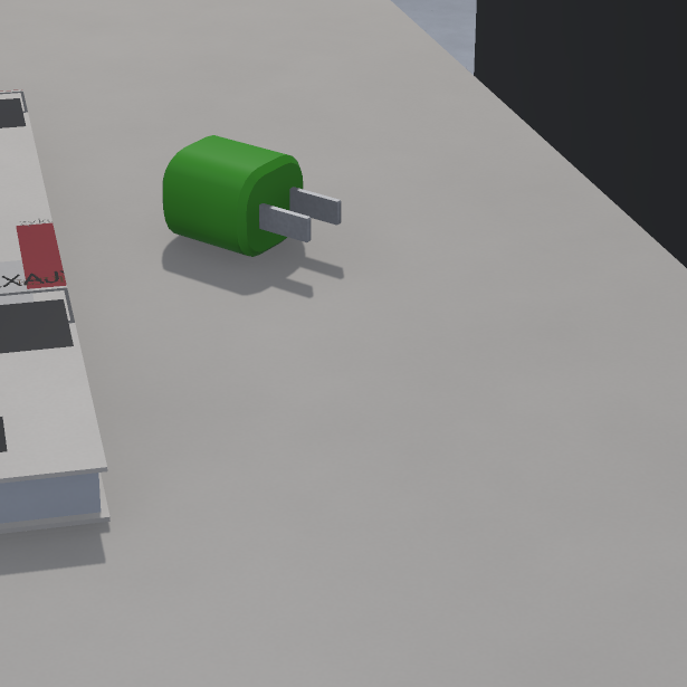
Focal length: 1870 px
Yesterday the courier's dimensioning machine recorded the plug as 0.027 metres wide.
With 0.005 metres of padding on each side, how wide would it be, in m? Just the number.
0.037
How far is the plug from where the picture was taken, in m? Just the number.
0.455
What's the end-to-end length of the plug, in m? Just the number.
0.046
